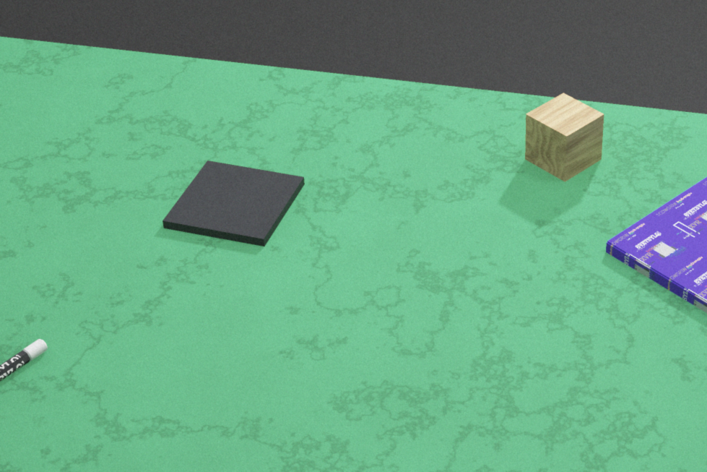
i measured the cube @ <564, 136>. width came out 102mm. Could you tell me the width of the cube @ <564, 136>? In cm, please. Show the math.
Real size = 10.2 cm (given)
So the width is 10.2 cm.
